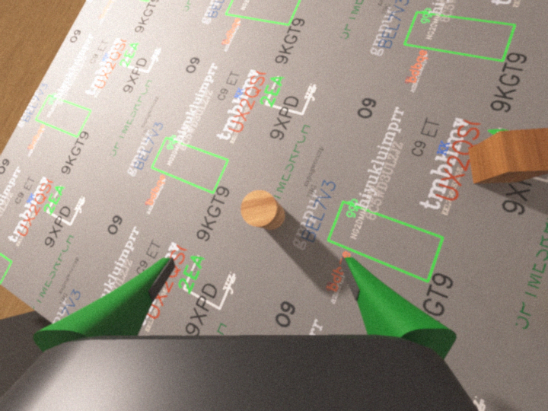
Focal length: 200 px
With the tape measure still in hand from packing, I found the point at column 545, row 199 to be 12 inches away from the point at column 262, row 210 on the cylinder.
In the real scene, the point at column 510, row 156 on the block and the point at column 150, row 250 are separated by 17 inches, point to point.
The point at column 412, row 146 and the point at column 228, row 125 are 10 inches apart.
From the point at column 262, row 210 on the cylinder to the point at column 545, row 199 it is 12 inches.
